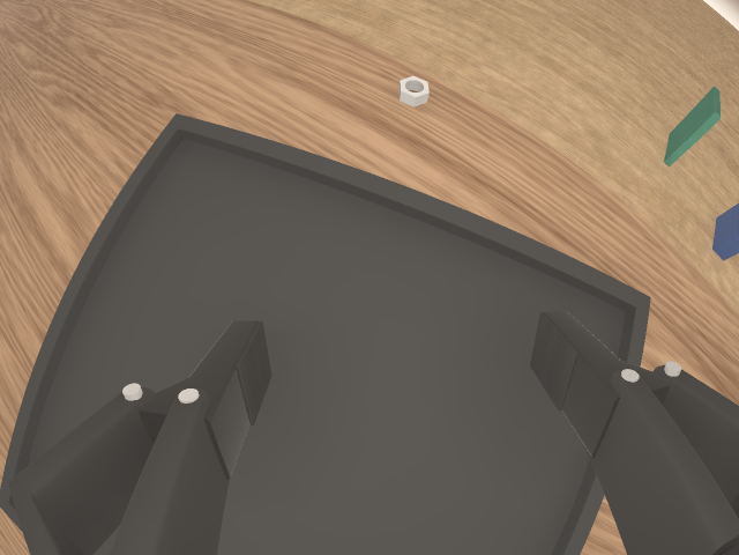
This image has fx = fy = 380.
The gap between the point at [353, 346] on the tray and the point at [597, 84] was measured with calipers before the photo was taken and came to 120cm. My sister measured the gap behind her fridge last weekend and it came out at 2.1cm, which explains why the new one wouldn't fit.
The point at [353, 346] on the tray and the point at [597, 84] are 120cm apart.
